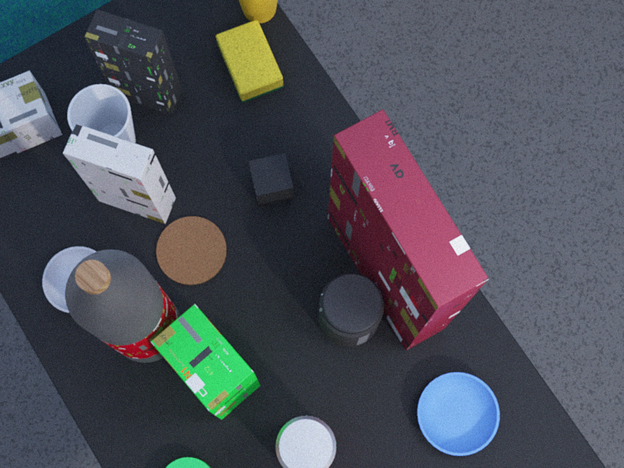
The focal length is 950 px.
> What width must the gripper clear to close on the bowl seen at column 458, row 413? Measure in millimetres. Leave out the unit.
97
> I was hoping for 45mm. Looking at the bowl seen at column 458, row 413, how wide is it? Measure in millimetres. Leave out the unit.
97
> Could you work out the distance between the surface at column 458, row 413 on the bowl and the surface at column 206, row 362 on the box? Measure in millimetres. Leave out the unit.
332
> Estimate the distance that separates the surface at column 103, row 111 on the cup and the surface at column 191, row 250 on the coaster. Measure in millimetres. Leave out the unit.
212
